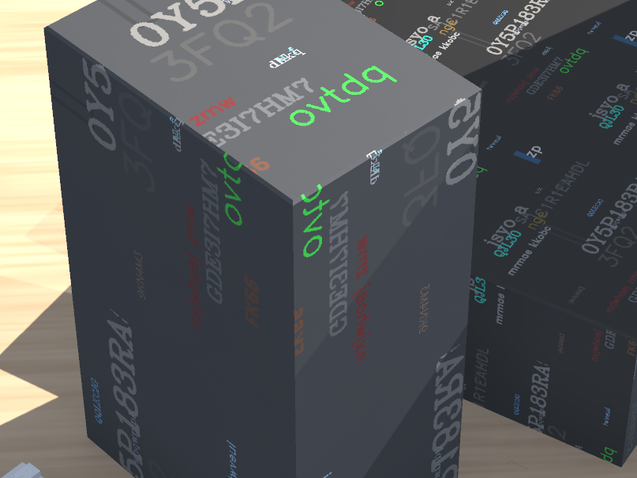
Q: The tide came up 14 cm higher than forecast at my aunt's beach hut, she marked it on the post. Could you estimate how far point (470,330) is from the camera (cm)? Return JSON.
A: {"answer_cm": 67.9}
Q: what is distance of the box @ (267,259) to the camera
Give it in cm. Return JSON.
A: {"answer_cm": 55}
